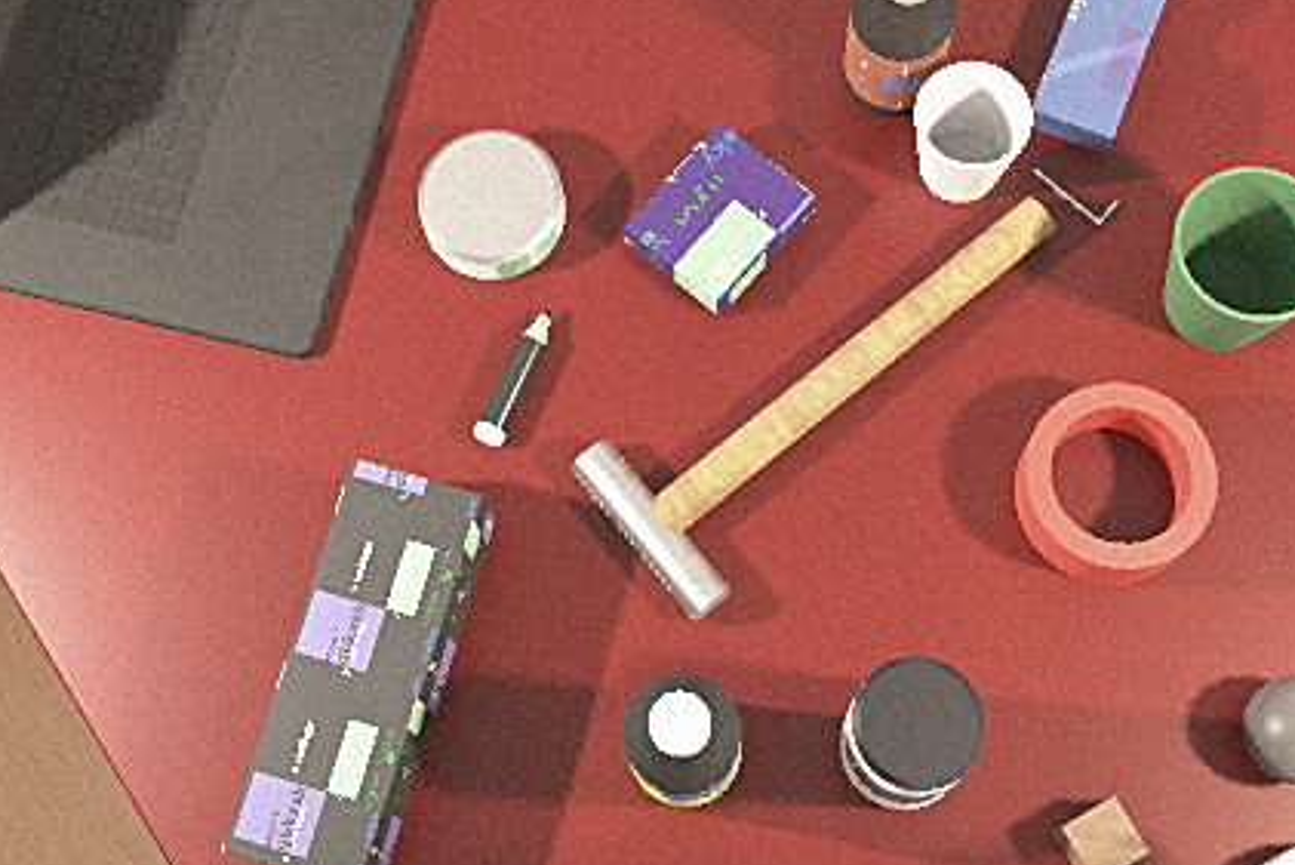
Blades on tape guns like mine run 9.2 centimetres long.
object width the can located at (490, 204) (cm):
8.5
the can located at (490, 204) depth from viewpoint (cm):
128.3
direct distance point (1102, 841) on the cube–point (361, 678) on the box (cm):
39.7
